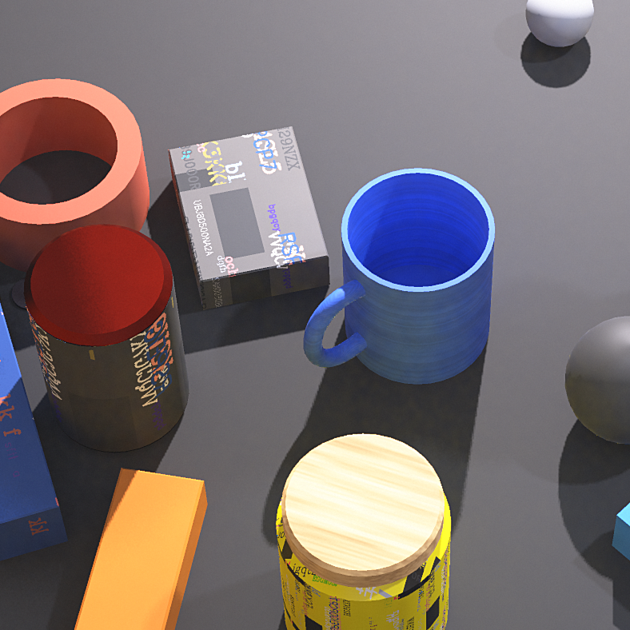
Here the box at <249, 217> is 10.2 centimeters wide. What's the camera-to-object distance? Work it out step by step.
True size = 10.2 cm (given)
Edges: (184, 232), (313, 201)
Apparent size = sqrt((313 - 184)^2 + (232 - 201)^2) = 133 px
Focal length: about 2240 px
Distance = focal length * true size / apparent size = 2240 * 10.2 / 133 = 171.8 cm
